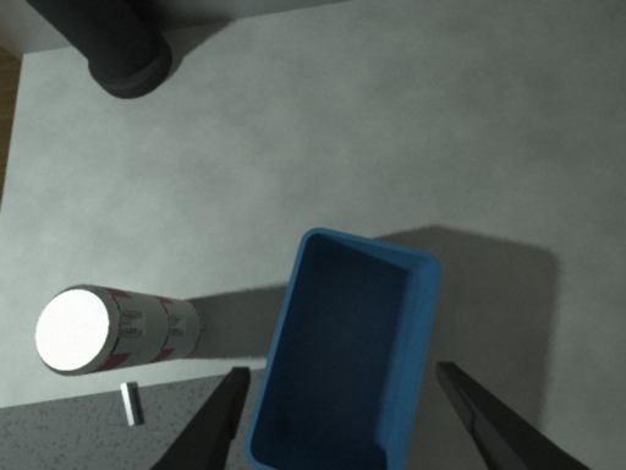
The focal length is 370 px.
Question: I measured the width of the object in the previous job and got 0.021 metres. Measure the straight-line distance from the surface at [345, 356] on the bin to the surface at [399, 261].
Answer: About 0.095 metres

